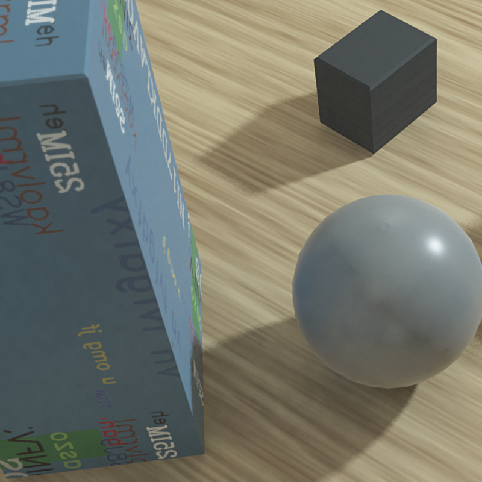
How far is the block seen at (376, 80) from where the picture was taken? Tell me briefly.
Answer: The block seen at (376, 80) sits 17.8 inches from the camera.
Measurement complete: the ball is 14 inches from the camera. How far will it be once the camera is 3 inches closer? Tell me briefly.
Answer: That comes to 11 inches.
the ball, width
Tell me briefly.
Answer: The width across the ball works out to 2.6 inches.
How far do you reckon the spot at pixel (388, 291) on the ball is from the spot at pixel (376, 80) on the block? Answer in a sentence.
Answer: The spot at pixel (388, 291) on the ball and the spot at pixel (376, 80) on the block are 5 inches apart.
